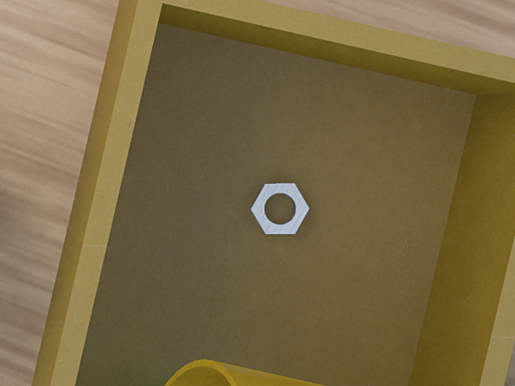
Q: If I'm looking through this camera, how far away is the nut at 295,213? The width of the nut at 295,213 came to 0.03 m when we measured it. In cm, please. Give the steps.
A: True size ≈ 3.0 cm, as given
Edges: (248, 208), (308, 208)
Size in the image = 308 − 248 = 60 px
Focal length ≈ 2650 px
Distance from the camera = focal length × true size ÷ size in the image = 2650 × 3.0 ÷ 60 = 132.5 cm
